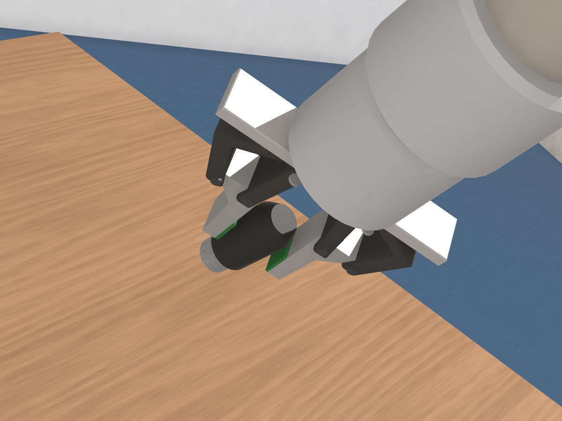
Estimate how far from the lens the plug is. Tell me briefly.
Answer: About 51.7 centimetres.
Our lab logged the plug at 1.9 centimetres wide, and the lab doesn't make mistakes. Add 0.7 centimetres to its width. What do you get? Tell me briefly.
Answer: Going by the figure you gave, it's 2.6 centimetres.
